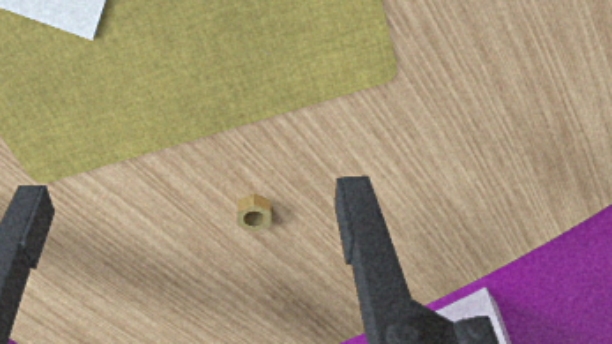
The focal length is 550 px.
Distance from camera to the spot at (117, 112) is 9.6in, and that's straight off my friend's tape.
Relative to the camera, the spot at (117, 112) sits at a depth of 9.6in.
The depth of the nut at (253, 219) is 11.6in.
